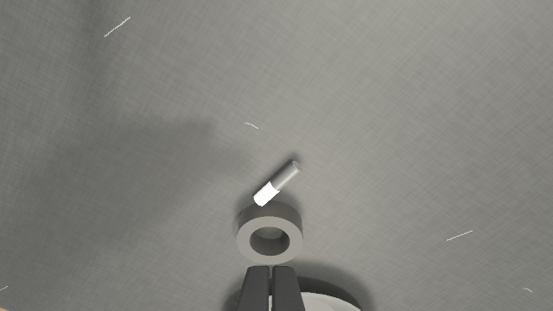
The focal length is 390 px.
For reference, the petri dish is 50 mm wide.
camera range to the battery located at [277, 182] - 285 mm
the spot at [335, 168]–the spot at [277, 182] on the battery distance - 44 mm
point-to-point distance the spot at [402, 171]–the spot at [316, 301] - 159 mm
